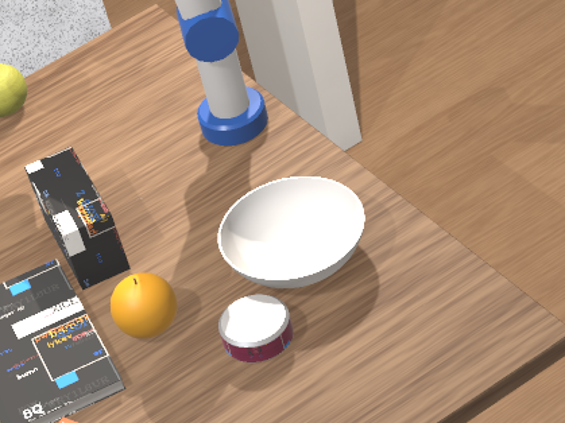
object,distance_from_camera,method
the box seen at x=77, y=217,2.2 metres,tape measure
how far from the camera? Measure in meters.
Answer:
2.2 metres
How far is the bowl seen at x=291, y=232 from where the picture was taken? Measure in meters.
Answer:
About 2.24 metres
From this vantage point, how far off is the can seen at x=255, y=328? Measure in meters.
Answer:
About 2.09 metres
